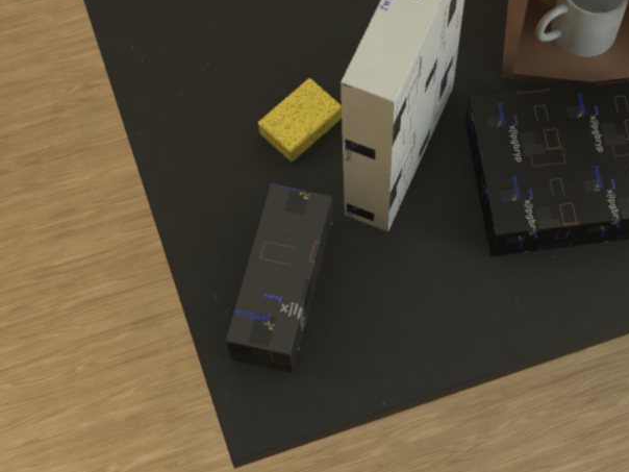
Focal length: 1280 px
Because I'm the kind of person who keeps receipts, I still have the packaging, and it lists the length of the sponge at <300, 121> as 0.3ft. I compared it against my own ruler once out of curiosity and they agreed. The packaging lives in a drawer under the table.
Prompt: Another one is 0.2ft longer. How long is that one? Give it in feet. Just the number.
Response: 0.5

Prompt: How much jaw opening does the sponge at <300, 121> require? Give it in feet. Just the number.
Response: 0.2

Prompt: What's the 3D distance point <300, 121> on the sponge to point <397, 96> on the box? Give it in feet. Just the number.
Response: 1

